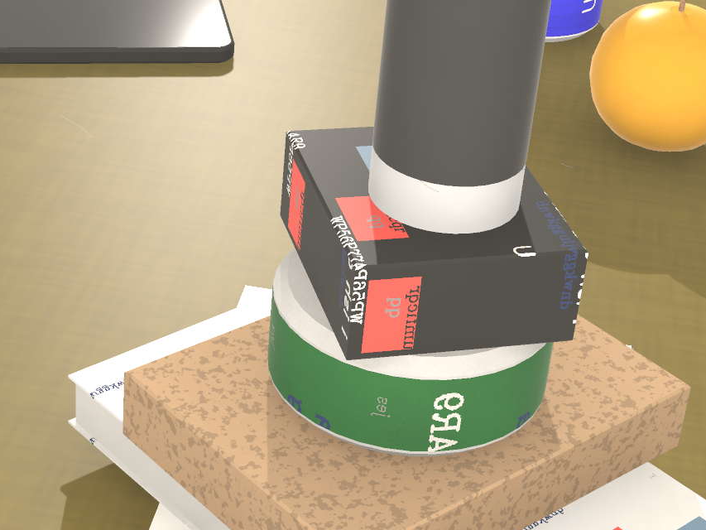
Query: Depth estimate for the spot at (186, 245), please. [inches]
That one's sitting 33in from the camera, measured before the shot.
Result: 33
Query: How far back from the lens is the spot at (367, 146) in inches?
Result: 24.9
